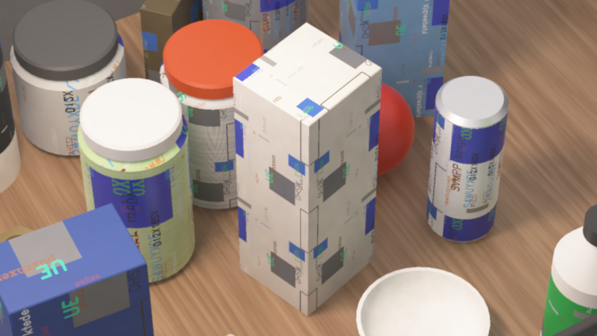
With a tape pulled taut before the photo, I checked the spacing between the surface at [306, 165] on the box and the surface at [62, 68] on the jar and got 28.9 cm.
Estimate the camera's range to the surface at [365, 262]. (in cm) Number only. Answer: 151.8
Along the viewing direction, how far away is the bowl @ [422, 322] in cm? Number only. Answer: 147.6
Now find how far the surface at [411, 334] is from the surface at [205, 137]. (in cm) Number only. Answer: 23.9
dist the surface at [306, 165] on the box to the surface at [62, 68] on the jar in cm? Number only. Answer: 28.9
